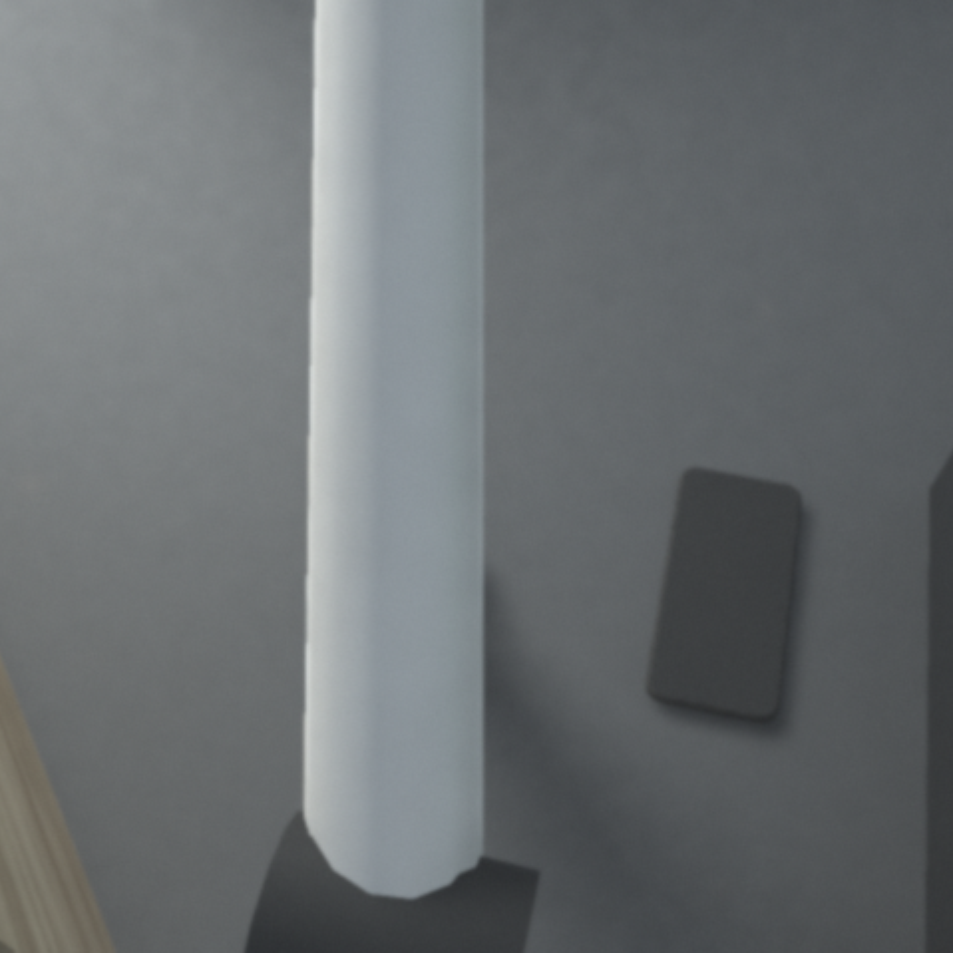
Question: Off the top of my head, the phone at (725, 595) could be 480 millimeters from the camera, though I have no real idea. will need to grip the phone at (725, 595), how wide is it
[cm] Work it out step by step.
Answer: Distance ~ 74.3 cm
Edges: (661, 584), (788, 605)
Span in the image = sqrt((788 - 661)**2 + (605 - 584)**2) = 129 px
Focal length ~ 1350 px
Actual span = distance * span in the image / focal length = 74.3 * 129 / 1350 = 7.1 cm
